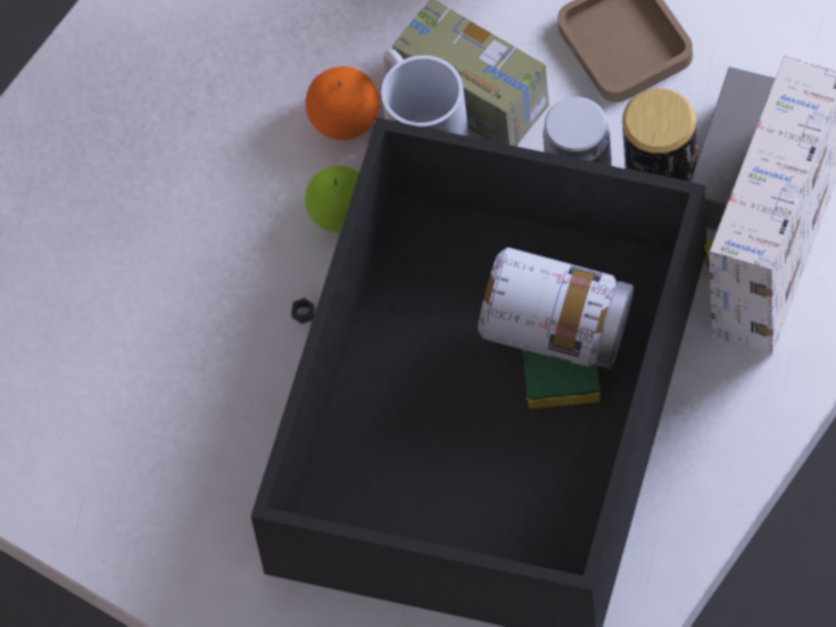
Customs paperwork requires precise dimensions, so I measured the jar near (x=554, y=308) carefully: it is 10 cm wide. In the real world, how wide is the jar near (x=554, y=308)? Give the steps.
Real size = 10.0 cm, as given
So the width is 10.0 cm.
